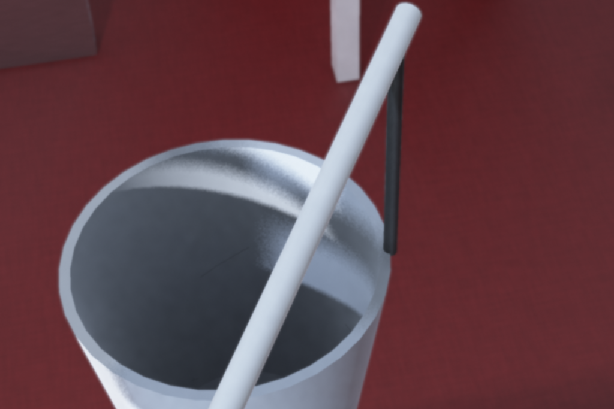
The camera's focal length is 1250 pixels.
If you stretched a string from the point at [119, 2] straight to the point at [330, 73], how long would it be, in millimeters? About 419 mm.
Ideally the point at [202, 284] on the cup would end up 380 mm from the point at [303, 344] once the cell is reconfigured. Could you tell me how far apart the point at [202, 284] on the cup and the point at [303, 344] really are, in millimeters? About 40 mm.
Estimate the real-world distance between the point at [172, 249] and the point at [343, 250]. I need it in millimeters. About 54 mm.
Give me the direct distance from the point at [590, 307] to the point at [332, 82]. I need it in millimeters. About 589 mm.
